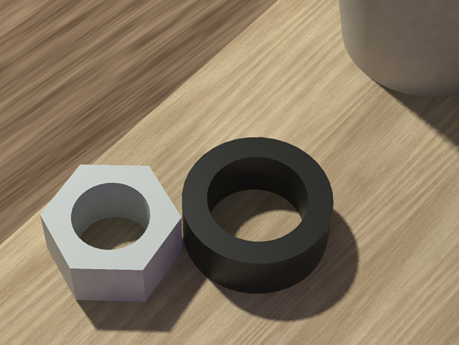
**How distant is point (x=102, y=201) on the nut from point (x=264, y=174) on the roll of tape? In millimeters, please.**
Around 54 mm.

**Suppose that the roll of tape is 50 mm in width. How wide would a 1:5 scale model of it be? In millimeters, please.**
10 mm.

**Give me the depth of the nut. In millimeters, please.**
Around 410 mm.

